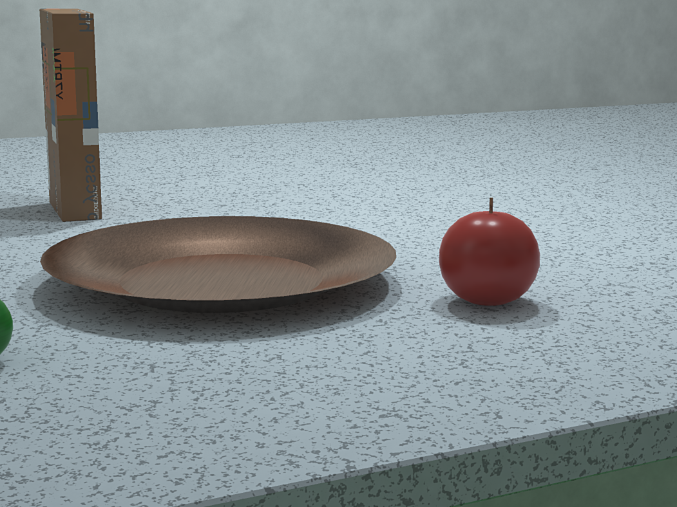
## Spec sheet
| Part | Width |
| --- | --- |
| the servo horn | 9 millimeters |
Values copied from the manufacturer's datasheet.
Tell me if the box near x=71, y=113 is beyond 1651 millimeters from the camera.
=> no
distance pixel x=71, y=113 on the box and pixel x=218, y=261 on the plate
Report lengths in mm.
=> My estimate is 232 millimeters.
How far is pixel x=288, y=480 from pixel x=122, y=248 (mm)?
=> They're about 420 millimeters apart.
